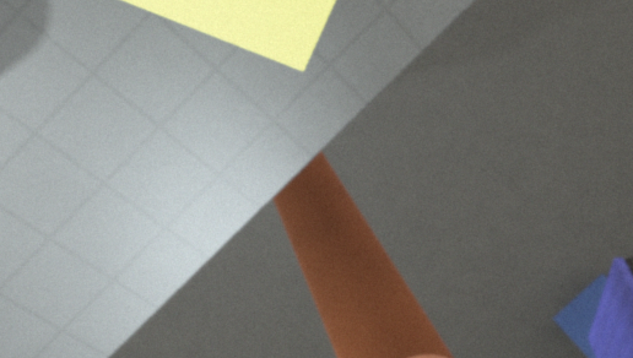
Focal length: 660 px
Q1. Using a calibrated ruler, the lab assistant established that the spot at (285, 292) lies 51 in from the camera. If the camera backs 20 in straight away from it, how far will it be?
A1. 71 in.

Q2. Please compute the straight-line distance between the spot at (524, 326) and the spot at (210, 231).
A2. 49.4 in.

